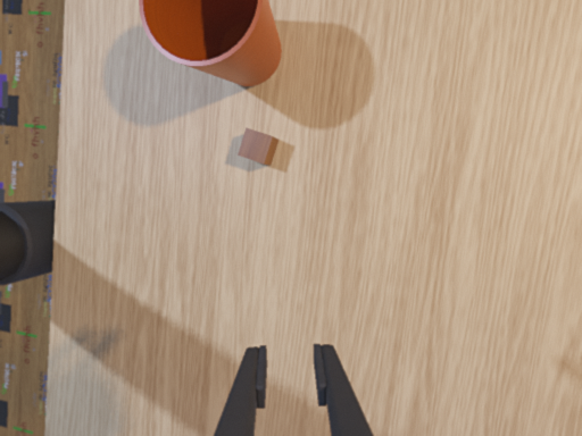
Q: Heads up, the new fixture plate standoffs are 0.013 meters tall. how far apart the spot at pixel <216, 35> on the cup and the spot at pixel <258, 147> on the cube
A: roughly 0.111 meters
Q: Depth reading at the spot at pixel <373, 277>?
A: roughly 0.37 meters
